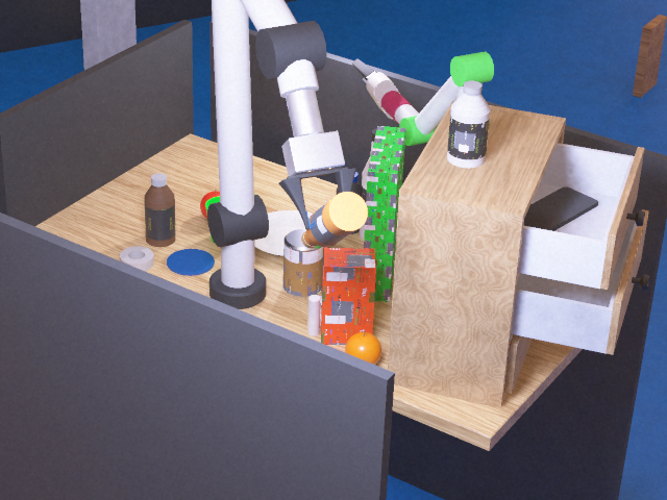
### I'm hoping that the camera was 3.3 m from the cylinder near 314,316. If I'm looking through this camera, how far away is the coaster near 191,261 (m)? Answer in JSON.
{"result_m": 2.93}

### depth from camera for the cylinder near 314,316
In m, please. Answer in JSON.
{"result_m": 2.72}

